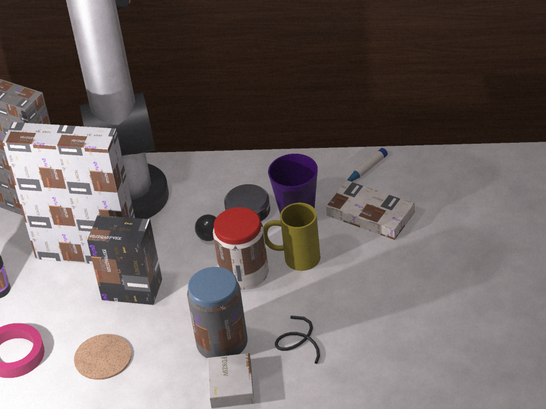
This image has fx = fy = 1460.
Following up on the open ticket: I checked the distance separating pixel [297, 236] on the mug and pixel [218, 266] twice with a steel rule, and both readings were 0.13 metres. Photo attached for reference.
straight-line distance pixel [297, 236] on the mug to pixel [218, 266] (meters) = 0.13
